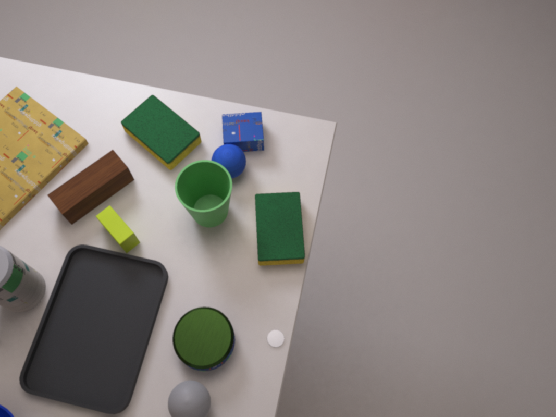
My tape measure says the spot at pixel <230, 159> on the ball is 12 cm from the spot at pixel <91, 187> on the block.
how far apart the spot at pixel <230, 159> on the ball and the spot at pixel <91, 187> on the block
12 cm
